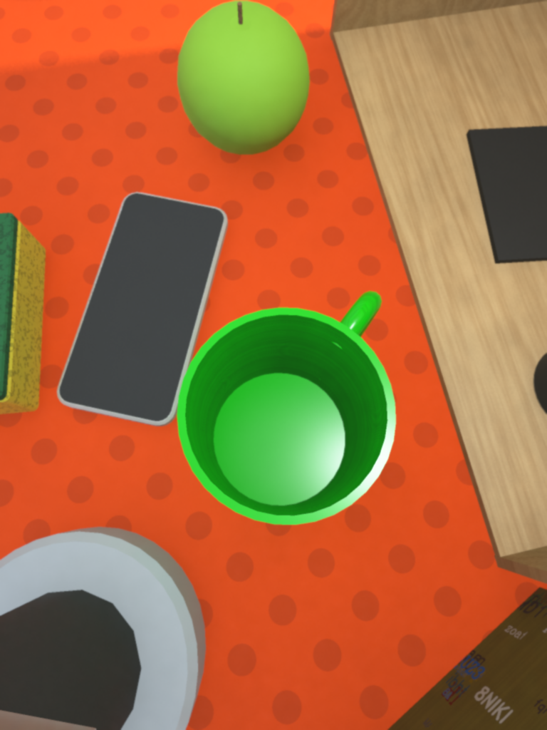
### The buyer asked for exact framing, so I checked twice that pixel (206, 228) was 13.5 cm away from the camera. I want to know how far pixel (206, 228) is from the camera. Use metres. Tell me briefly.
According to the information above, 0.135 m.

